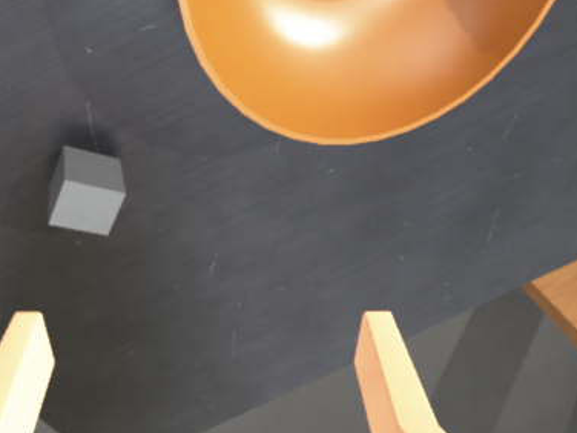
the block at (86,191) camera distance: 0.26 metres.
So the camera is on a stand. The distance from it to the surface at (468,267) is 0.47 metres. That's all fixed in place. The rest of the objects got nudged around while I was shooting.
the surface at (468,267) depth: 0.47 metres.
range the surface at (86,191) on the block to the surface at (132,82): 0.06 metres.
